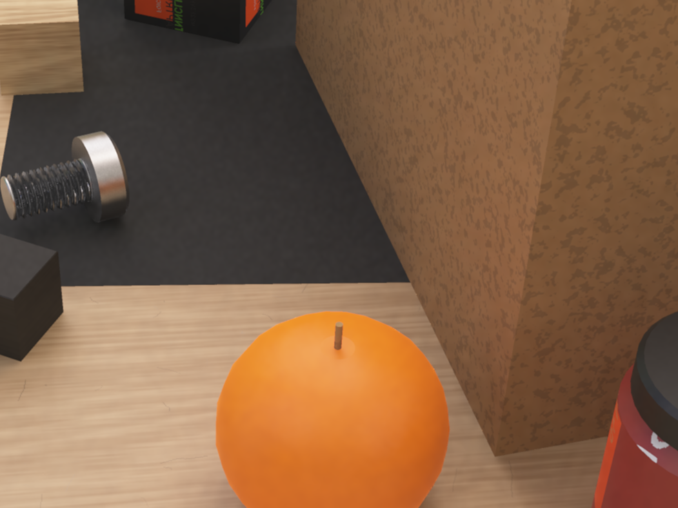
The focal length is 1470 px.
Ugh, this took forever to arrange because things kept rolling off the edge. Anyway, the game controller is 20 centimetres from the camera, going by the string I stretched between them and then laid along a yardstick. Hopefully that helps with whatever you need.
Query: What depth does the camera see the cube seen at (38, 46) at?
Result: 70.8 centimetres.
